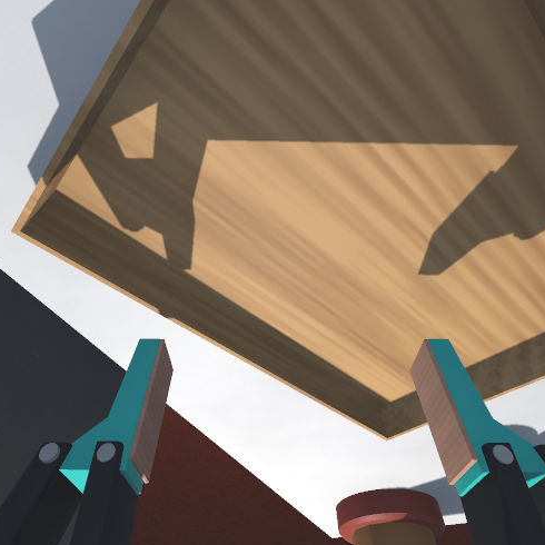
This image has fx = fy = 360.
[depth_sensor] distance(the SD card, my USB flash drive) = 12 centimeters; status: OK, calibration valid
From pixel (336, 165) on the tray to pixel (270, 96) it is 3 centimeters.
